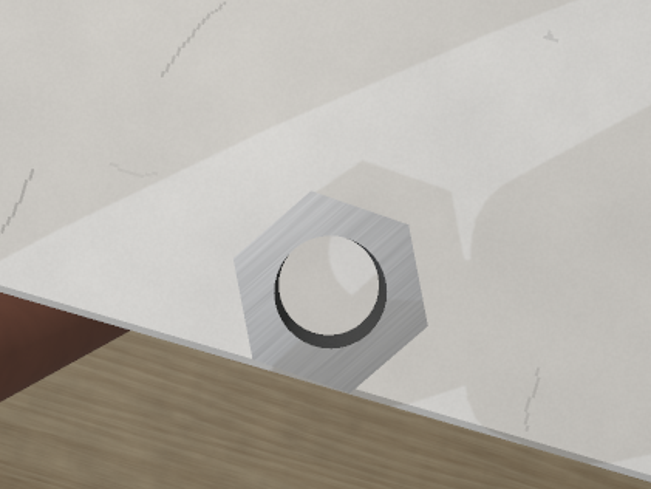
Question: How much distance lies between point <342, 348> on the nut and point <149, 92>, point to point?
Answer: 3 inches

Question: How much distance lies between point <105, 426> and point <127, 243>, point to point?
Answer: 39 inches

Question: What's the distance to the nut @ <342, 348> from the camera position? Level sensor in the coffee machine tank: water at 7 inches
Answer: 6 inches

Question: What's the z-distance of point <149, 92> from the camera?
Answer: 7 inches

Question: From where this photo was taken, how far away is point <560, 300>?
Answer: 7 inches

